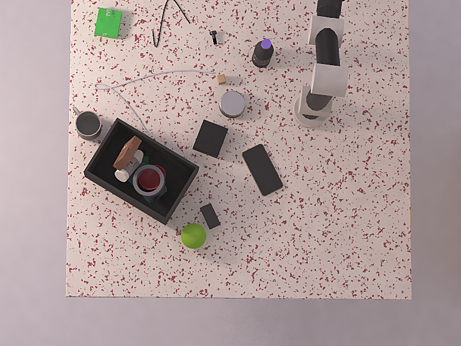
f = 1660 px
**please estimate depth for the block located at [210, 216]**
around 5.27 metres

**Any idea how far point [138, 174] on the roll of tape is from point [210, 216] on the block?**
around 0.27 metres

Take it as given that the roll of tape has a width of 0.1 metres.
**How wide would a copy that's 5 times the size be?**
0.5 metres

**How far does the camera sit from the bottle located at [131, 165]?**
around 5.04 metres

